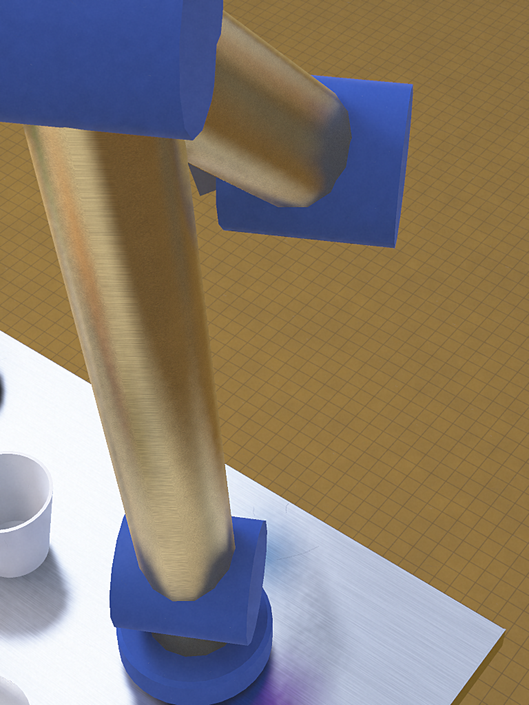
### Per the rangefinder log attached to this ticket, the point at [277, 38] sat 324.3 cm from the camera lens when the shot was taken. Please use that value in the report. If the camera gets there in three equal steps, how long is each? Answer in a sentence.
That comes to 108.1 cm.

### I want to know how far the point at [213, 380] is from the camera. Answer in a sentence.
The camera is 85.5 cm from the point at [213, 380].

